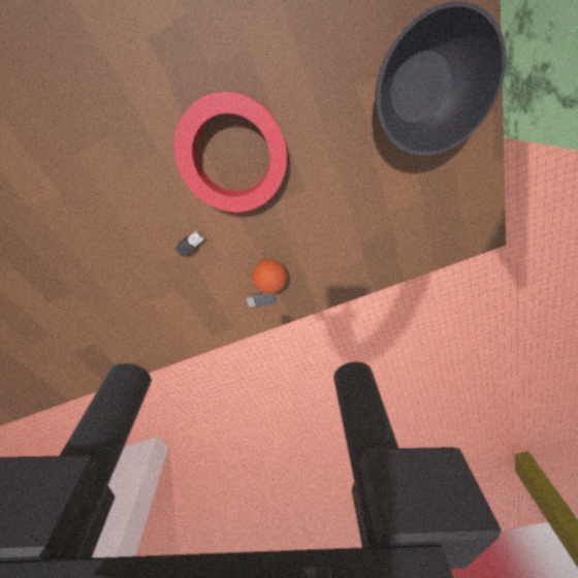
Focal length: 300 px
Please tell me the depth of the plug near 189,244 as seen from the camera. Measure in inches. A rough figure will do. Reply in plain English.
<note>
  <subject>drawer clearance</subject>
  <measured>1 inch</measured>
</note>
The depth of the plug near 189,244 is 14 inches.

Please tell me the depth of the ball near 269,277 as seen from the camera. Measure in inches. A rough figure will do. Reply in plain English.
The depth of the ball near 269,277 is 14 inches.

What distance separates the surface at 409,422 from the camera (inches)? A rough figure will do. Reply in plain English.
The camera depth at the surface at 409,422 is 83 inches.

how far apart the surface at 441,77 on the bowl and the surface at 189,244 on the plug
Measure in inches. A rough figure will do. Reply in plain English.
As the crow flies, the surface at 441,77 on the bowl to the surface at 189,244 on the plug is 12 inches.

